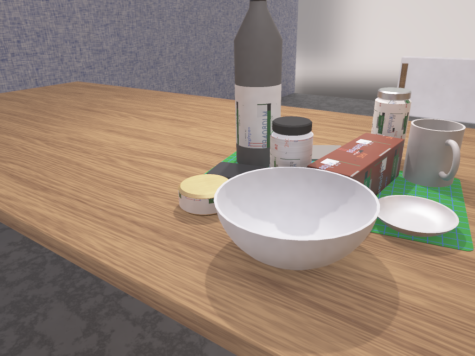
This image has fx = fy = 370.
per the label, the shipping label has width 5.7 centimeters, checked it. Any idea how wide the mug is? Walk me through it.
Depth ~ 60.3 cm
Endpoints: (406, 148), (460, 157)
Apparent size = sqrt((460 - 406)**2 + (157 - 148)**2) = 55 px
Actual size = depth * apparent size / focal length = 60.3 * 55 / 370 = 9.0 cm
